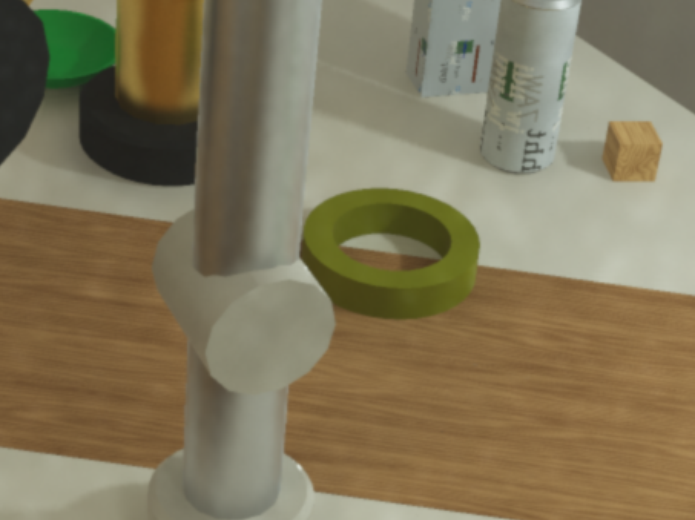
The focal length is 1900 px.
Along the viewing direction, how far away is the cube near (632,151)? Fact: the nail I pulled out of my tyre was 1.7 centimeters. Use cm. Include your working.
Physical span ≈ 4.1 cm
Edges: (603, 151), (660, 151)
Span in the image = 660 − 603 = 57 px
Distance from the camera = focal length × physical span ÷ span in the image = 1900 × 4.1 ÷ 57 = 136.7 cm
